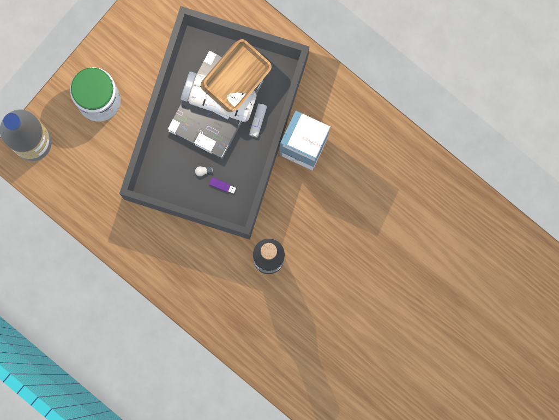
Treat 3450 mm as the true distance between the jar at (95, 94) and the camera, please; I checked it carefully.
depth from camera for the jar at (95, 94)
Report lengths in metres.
That's given as 3.45 m.
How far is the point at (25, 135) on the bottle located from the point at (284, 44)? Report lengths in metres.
Straight line: 0.52 m.
